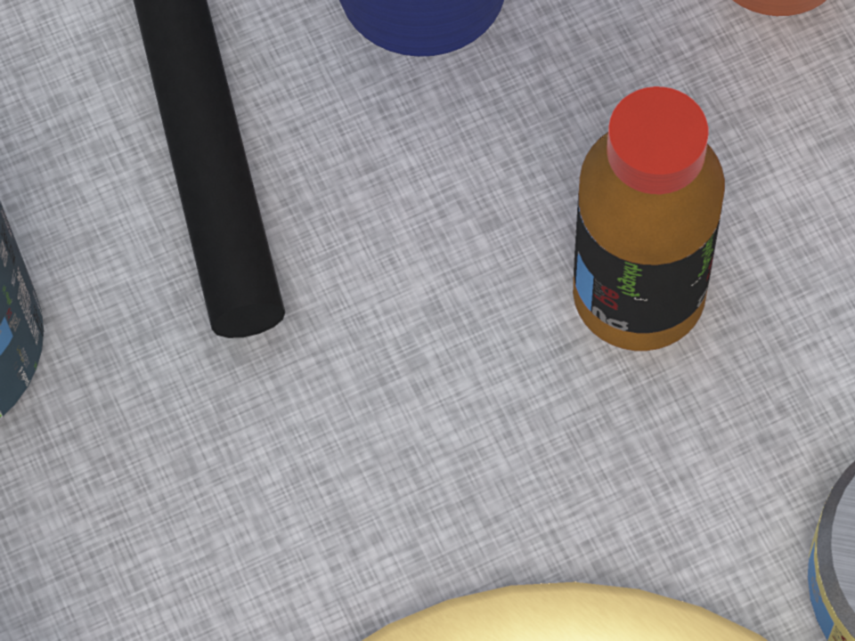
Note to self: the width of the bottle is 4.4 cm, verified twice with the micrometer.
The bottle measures 4.4 cm across.
